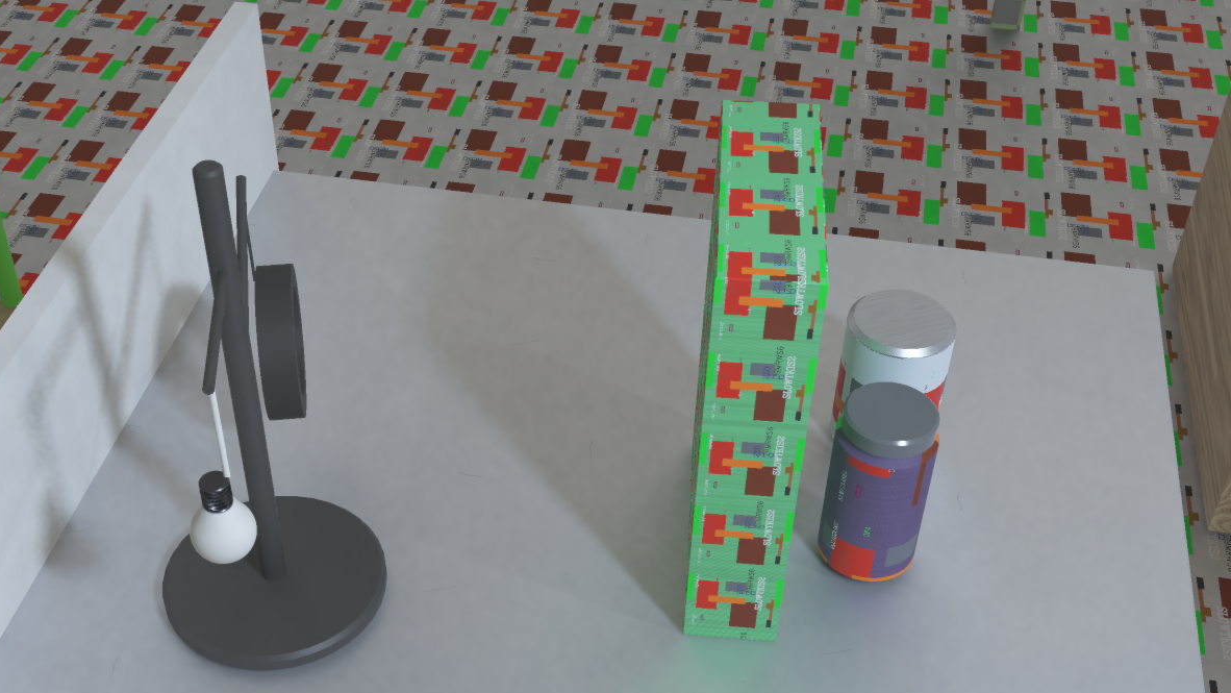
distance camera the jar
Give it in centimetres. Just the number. 101.2
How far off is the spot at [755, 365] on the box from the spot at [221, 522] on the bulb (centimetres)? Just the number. 30.4
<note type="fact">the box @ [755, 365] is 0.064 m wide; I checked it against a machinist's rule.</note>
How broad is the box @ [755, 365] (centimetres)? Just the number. 6.4
